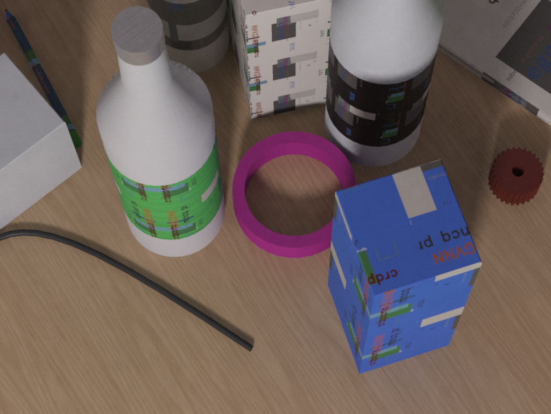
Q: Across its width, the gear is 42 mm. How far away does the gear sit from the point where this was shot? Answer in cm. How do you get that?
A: Real span = 4.2 cm (as stated)
Opposite edges: (492, 165), (539, 186)
Apparent span = √((539 − 492)² + (186 − 165)²) = 51 px
Focal length ≈ 1430 px
Distance = focal length × real span ÷ apparent span = 1430 × 4.2 ÷ 51 = 117.8 cm
